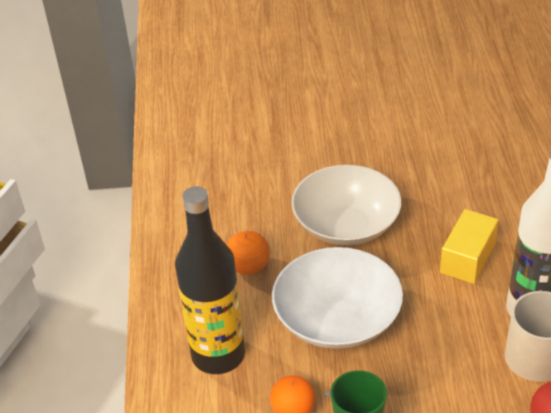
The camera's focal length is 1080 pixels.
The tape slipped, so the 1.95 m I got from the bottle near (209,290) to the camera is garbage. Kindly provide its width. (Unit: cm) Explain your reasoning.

Depth ≈ 136.6 cm
Endpoints: (178, 284), (236, 276)
Size in the image = √((236 − 178)² + (284 − 276)²) = 59 px
Actual size = depth × size in the image / focal length = 136.6 × 59 / 1080 = 7.5 cm
